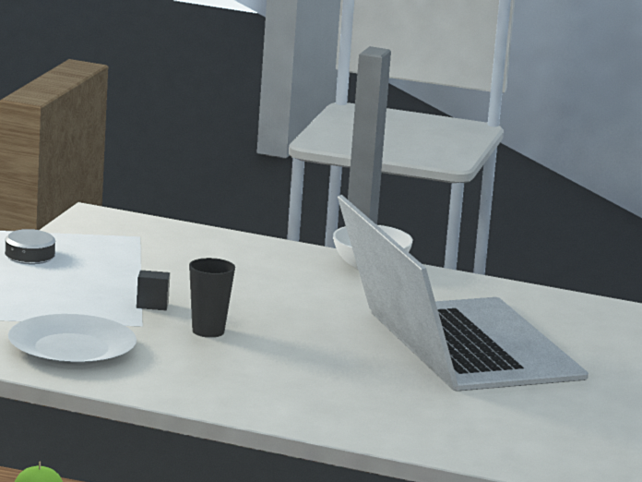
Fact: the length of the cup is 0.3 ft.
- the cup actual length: 0.3 ft
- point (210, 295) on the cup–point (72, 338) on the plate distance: 0.5 ft
